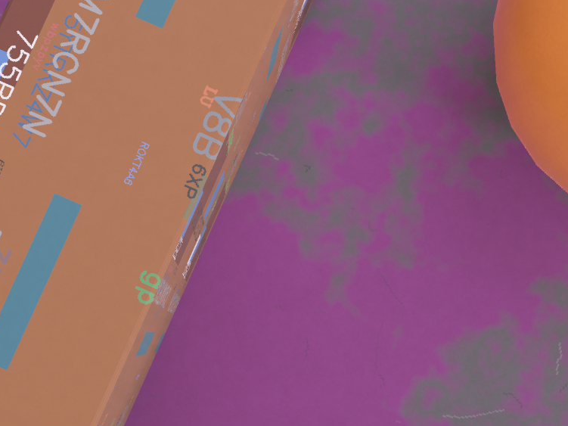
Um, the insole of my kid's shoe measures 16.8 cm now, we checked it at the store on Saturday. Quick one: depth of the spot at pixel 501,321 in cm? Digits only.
26.3
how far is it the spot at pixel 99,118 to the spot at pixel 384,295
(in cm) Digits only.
10.7
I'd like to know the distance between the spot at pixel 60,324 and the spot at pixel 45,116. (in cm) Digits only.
3.2
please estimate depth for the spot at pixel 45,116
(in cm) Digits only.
17.3
